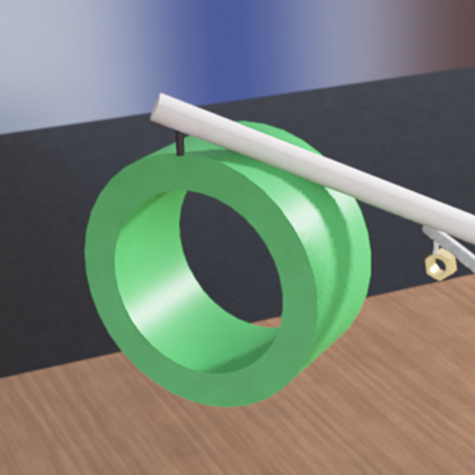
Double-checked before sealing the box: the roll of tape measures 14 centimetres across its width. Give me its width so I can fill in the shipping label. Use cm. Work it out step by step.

Real size: about 14.0 cm, as given
There's nothing to calculate: the width is 14.0 cm.
